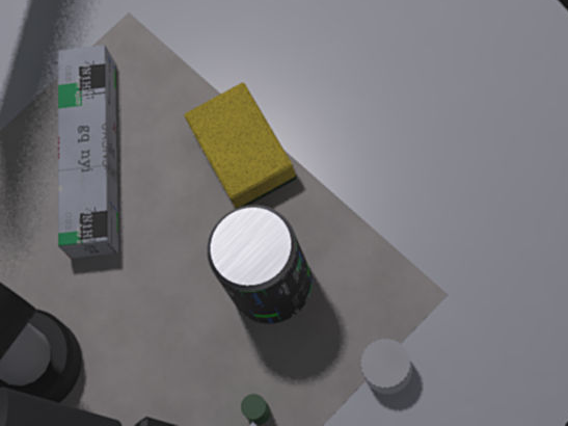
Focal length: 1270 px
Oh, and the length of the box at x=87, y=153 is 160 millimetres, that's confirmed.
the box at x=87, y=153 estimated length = 160 millimetres
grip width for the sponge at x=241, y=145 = 51 millimetres
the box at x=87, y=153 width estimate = 42 millimetres
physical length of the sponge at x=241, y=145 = 82 millimetres
